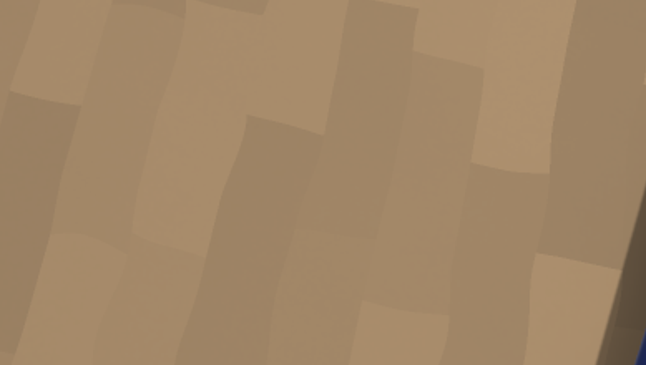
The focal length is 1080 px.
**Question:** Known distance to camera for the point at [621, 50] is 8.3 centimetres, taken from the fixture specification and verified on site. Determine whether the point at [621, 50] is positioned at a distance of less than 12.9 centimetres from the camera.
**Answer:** yep

